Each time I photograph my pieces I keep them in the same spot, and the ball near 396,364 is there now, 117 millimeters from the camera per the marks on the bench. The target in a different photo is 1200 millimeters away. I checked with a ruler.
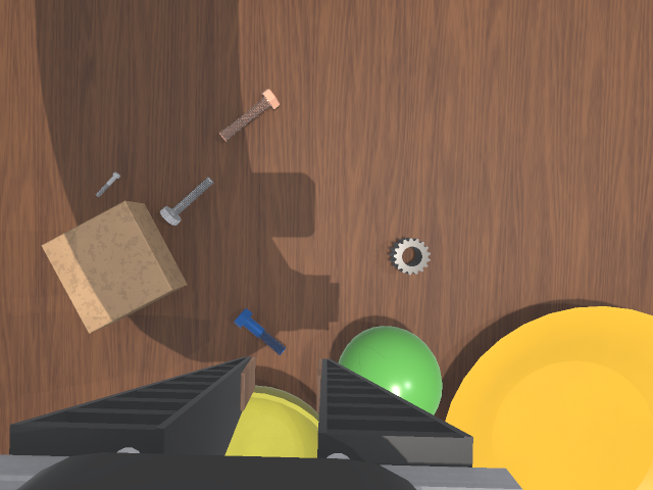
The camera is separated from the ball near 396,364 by 117 millimeters.
